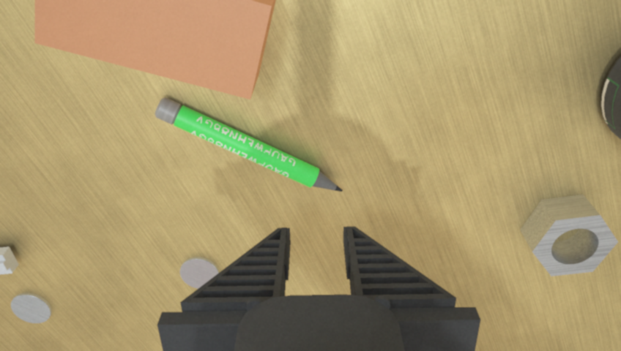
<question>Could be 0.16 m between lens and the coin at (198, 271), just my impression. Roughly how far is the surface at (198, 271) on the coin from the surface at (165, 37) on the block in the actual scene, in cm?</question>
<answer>12.9</answer>
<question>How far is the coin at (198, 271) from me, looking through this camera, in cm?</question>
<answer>26</answer>
